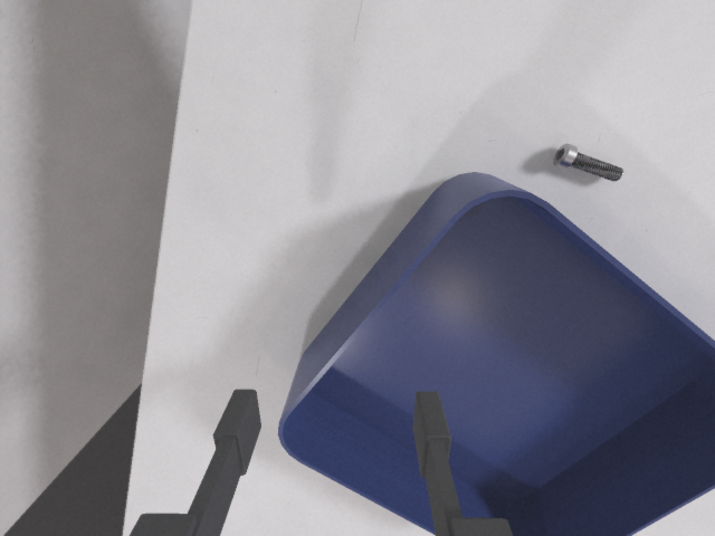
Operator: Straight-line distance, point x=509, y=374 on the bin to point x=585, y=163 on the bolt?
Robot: 14.7 centimeters
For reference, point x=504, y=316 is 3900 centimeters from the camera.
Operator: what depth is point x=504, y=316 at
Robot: About 23.4 centimeters, going by the photo. Is 3900 centimeters a typo?
